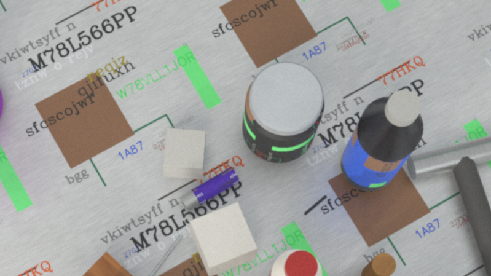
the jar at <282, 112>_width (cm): 7.7
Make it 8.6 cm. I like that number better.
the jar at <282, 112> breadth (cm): 7.7
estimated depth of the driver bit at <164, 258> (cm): 95.5
